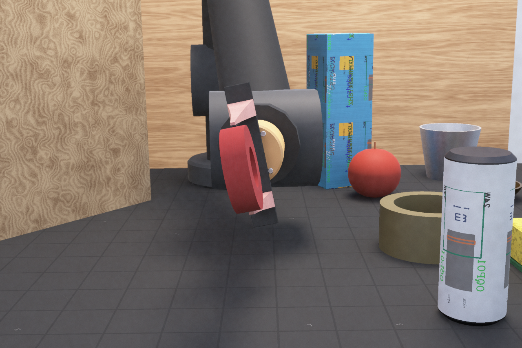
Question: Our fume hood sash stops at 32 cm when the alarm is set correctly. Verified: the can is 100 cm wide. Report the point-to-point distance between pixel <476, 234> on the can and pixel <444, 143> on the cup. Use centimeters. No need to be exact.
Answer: 50 cm

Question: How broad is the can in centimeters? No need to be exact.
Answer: I think there's been a mix-up: it looks like 5 cm, not 100 cm.

